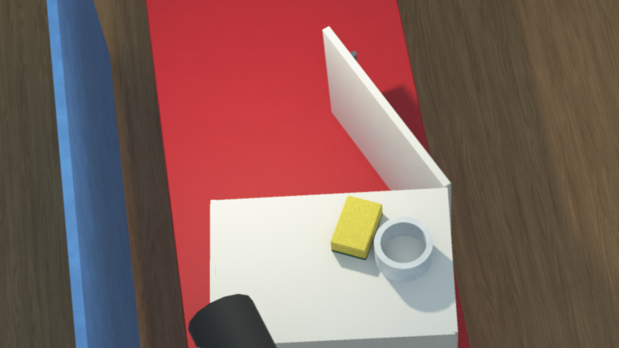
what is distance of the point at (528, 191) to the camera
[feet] 13.3 feet from the camera.
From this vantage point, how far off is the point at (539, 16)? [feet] Approximately 14.1 feet.
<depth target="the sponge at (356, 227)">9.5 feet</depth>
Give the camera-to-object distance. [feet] The camera is 9.5 feet from the sponge at (356, 227).
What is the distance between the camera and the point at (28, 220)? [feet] That's 13.5 feet.
